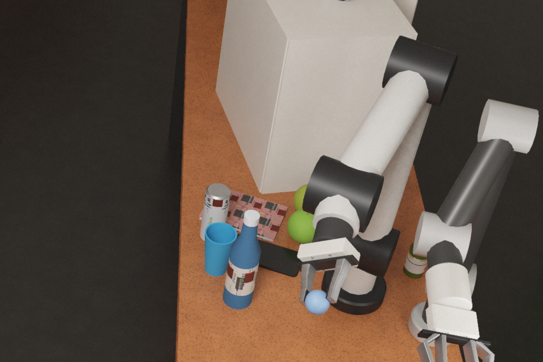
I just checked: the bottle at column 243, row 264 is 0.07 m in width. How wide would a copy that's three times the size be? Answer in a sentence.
Going by the figure you gave, it's 0.21 m.
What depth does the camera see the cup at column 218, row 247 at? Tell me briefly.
Depth: 2.41 m.
